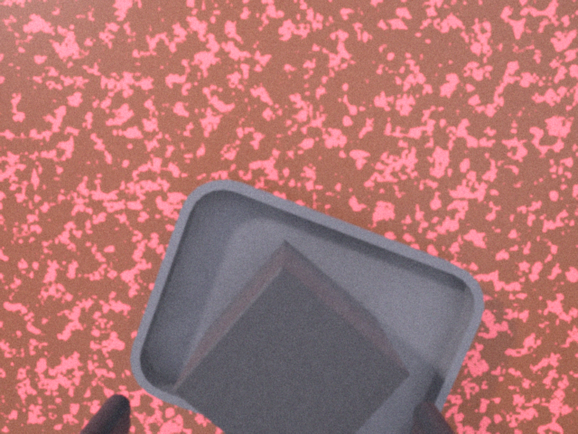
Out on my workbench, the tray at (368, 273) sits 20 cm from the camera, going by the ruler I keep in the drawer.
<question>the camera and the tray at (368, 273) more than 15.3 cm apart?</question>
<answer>Yep.</answer>
